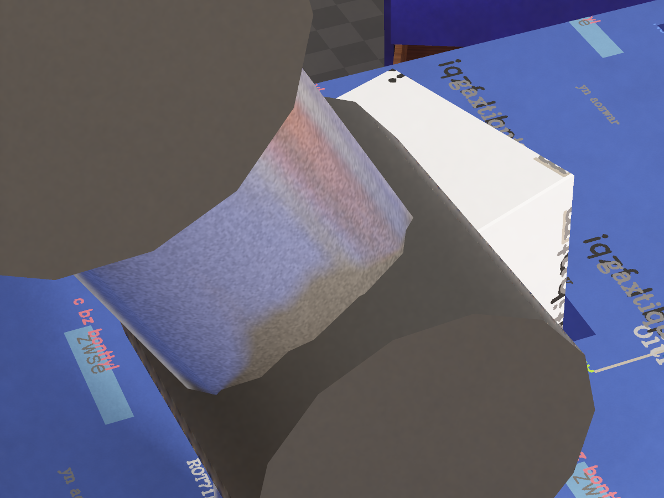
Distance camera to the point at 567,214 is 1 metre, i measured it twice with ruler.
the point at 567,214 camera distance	1 metre
